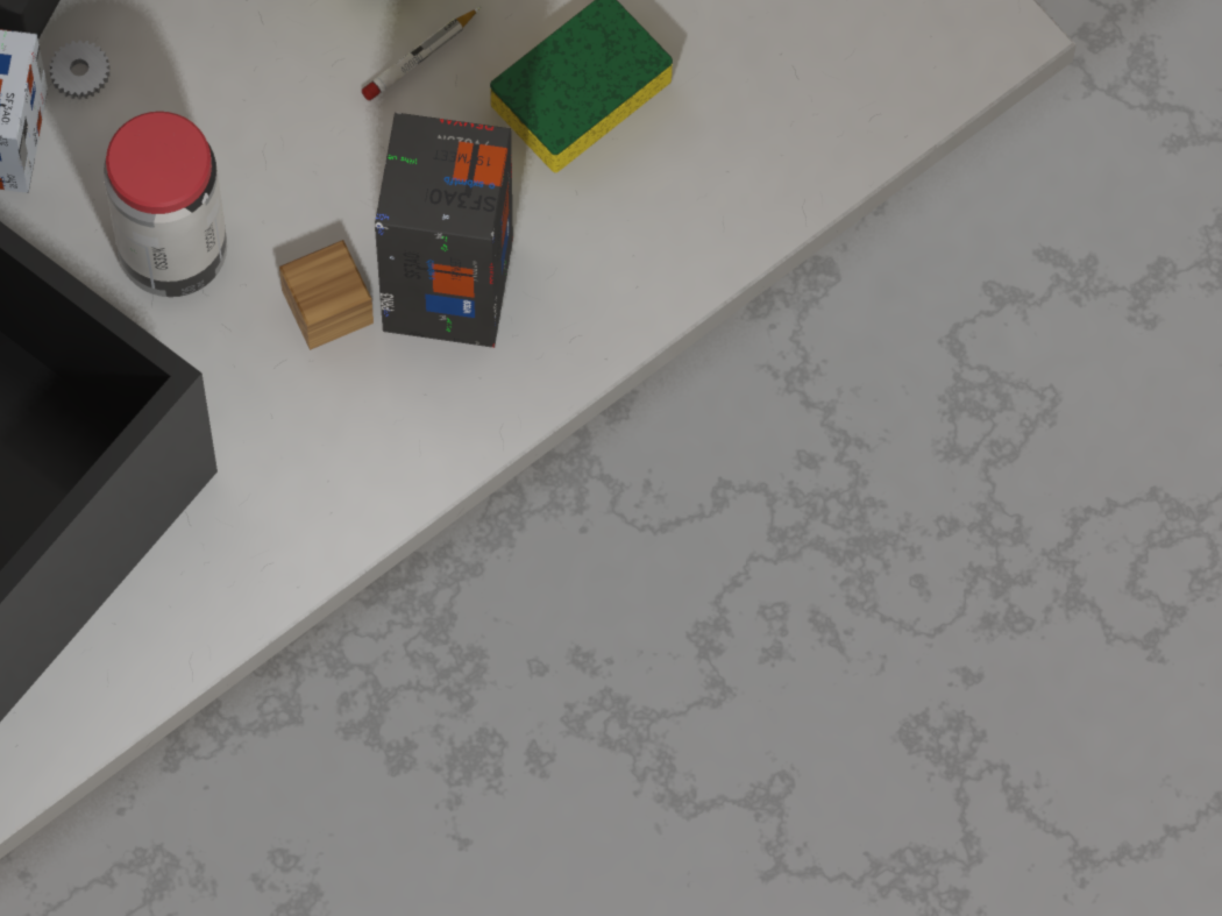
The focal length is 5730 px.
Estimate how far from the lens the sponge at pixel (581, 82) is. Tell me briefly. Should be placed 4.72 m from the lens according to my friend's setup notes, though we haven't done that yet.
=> The sponge at pixel (581, 82) has a depth from the camera of 3.65 m.
